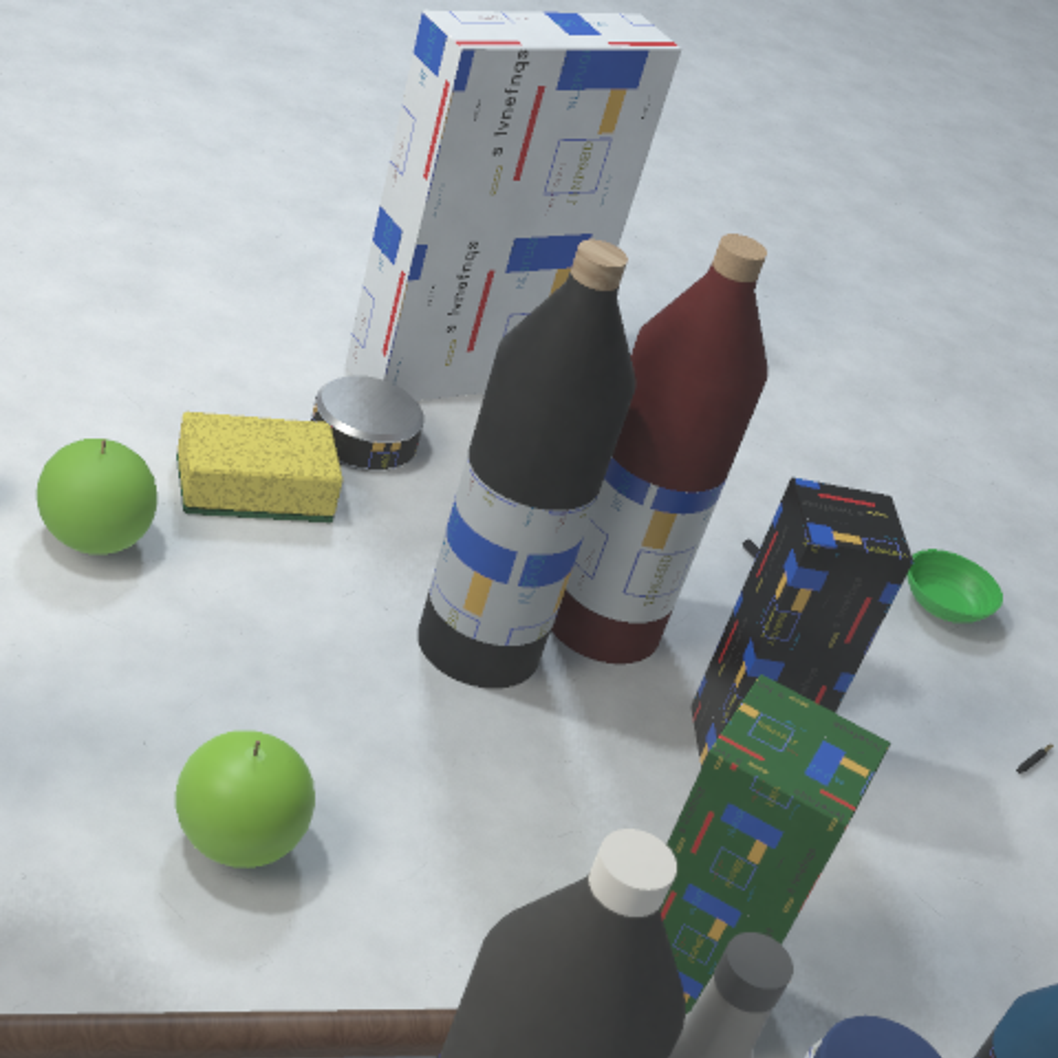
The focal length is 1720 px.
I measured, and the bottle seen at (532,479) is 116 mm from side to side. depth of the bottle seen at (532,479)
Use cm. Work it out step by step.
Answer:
Actual span ≈ 11.6 cm (as stated)
Endpoints: (473, 442), (601, 484)
Span in the image = √((601 − 473)² + (484 − 442)²) = 135 px
Distance = focal length × actual span ÷ span in the image = 1720 × 11.6 ÷ 135 = 147.8 cm
